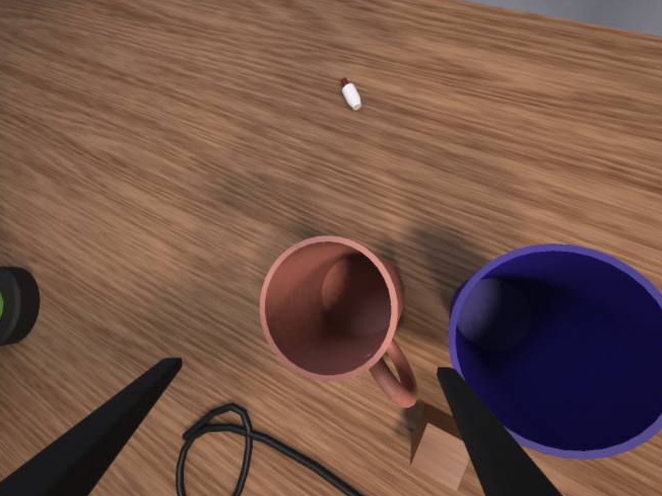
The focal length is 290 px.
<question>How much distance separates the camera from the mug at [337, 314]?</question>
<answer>249 mm.</answer>
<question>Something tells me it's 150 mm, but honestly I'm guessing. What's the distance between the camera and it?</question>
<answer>249 mm.</answer>
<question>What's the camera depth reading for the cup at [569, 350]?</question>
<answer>162 mm.</answer>
